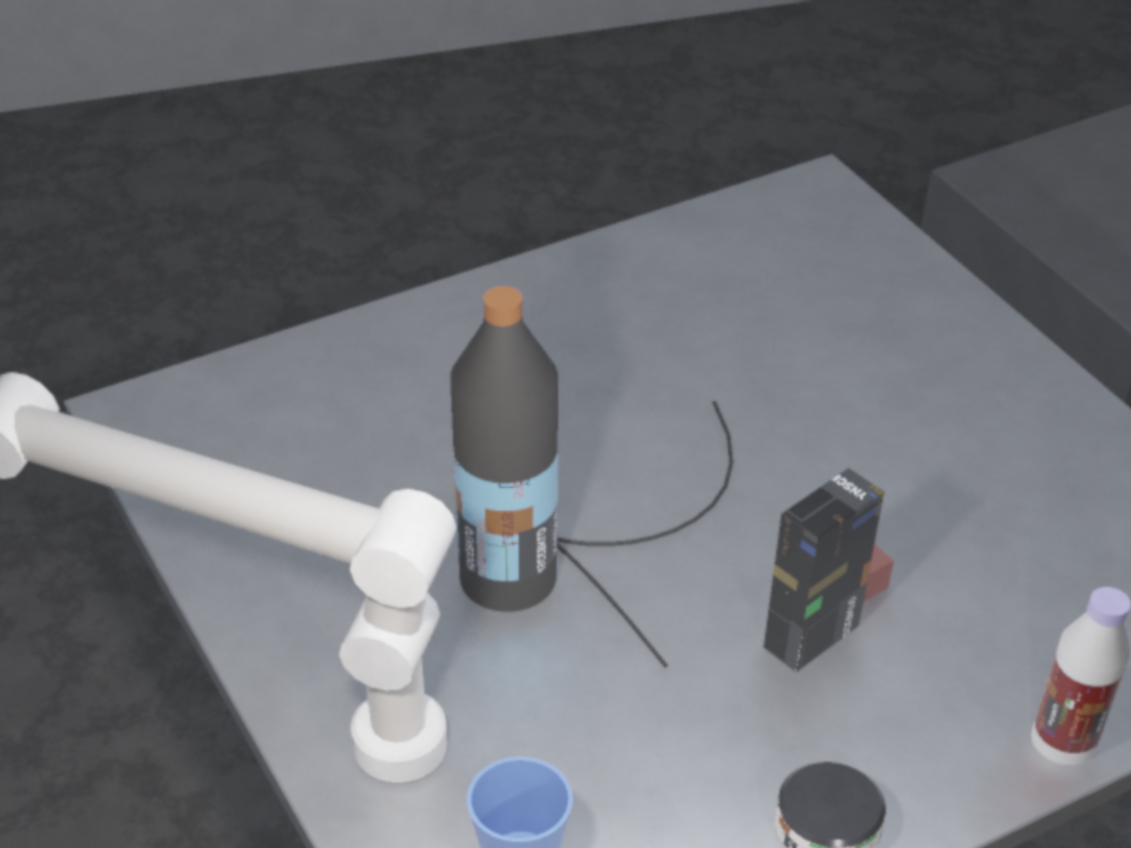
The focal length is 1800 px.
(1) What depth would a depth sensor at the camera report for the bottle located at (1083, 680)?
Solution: 141 centimetres
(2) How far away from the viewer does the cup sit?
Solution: 142 centimetres
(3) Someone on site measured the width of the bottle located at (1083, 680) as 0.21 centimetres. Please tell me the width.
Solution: 0.21 centimetres can't be right. It looks like about 5 centimetres.
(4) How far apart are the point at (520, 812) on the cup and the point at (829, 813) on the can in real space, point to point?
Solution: 24 centimetres
